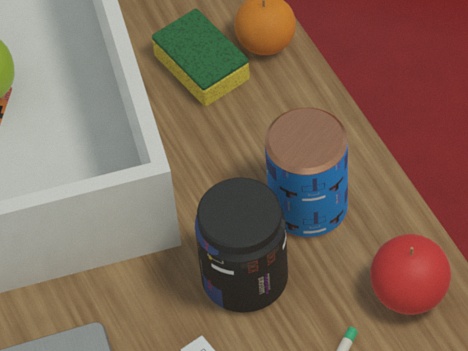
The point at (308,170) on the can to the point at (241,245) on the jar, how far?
~0.1 m
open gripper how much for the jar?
~0.08 m
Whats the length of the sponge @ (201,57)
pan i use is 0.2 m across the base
~0.09 m
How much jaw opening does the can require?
~0.07 m
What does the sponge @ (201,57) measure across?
~0.06 m
